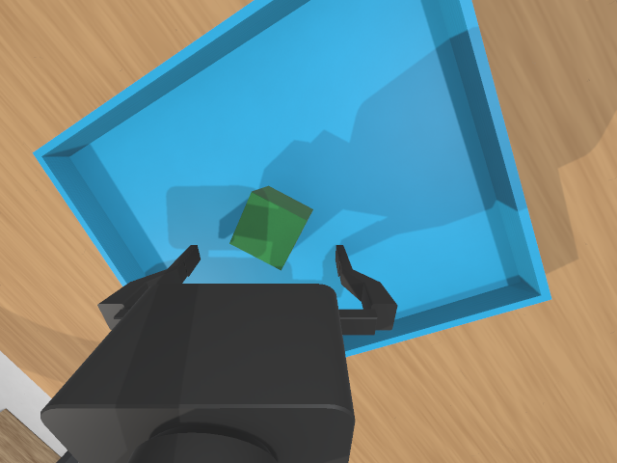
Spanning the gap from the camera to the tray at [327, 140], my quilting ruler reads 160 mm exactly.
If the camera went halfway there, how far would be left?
80 mm.
